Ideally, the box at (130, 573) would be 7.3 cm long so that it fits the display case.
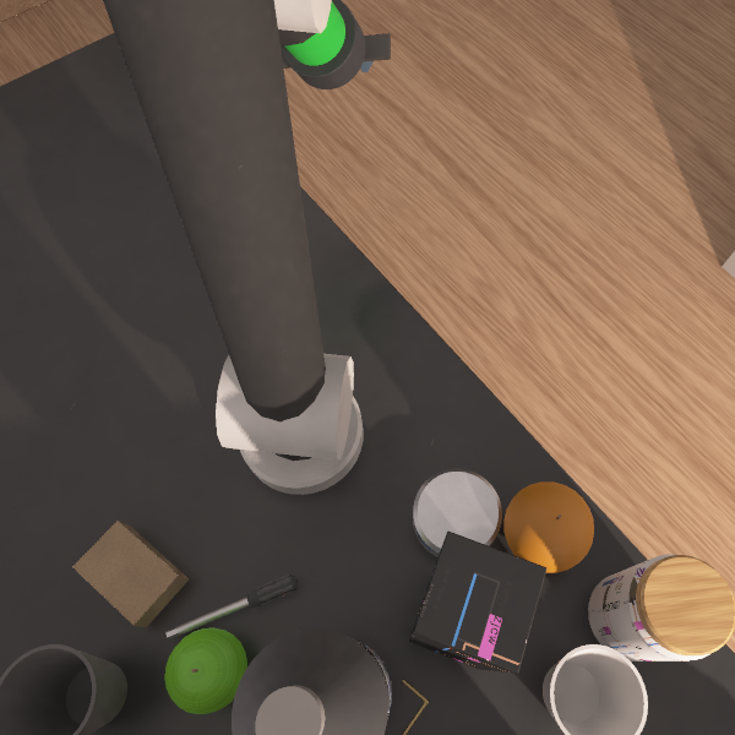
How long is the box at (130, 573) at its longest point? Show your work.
Distance from the camera ≈ 58.9 cm
Opposite edges: (97, 542), (164, 605)
Size in pixels = √((164 − 97)² + (605 − 542)²) = 92 px
Focal length ≈ 650 px
True size = distance from the camera × size in pixels ÷ focal length = 58.9 × 92 ÷ 650 = 8.3 cm
